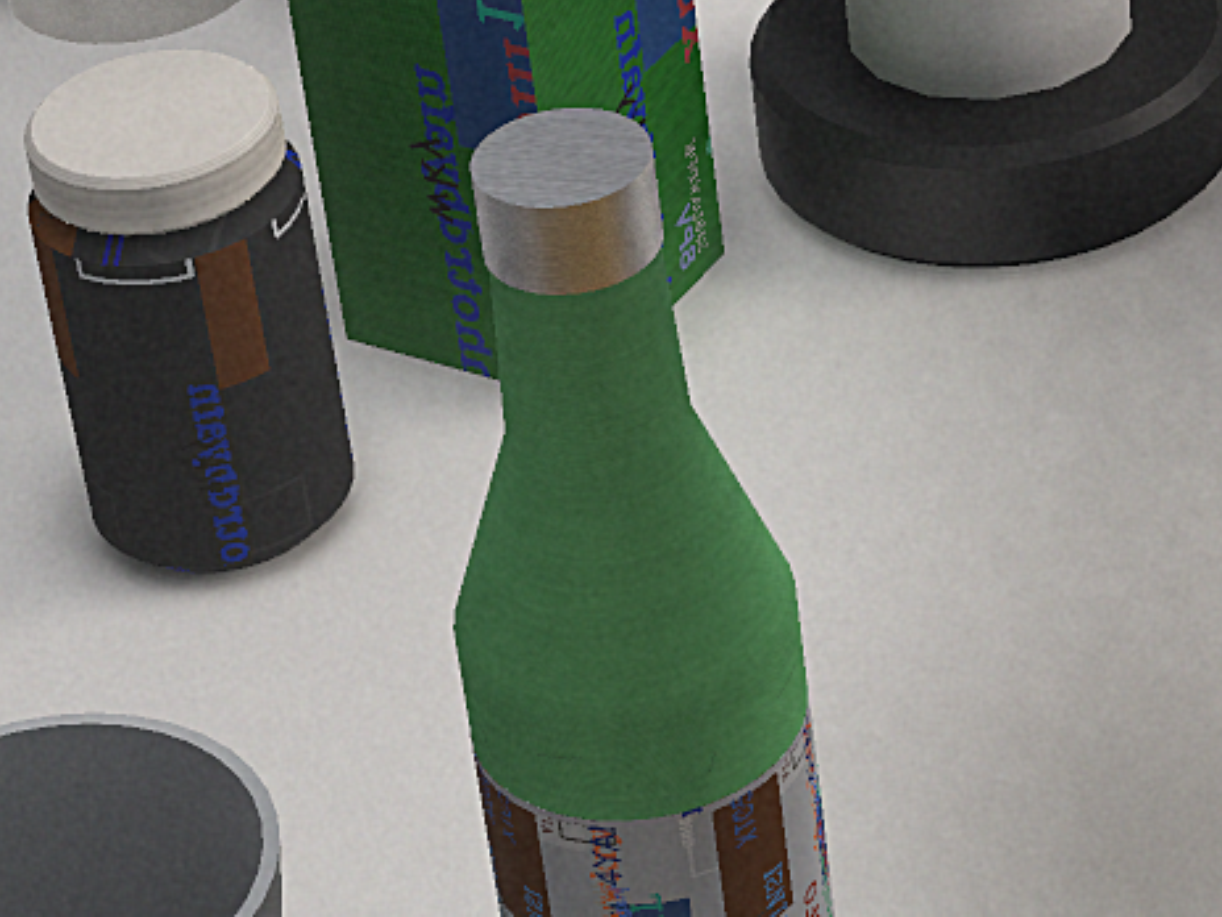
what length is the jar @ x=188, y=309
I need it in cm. ~11.8 cm
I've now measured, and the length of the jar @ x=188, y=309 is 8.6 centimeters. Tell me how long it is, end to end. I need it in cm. 8.6 cm
